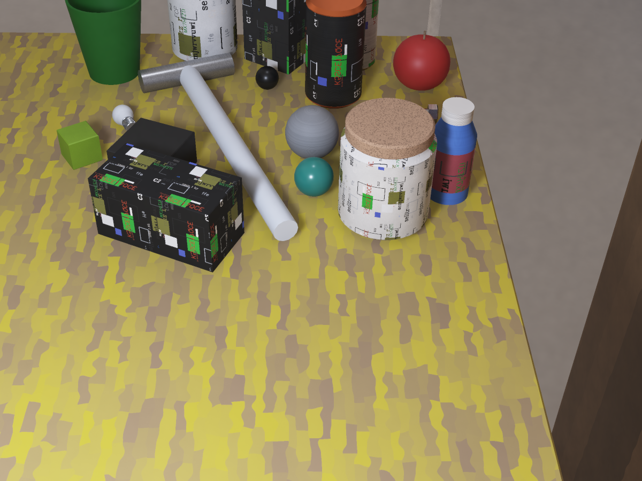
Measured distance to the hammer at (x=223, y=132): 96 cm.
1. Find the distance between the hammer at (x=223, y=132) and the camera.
96 cm
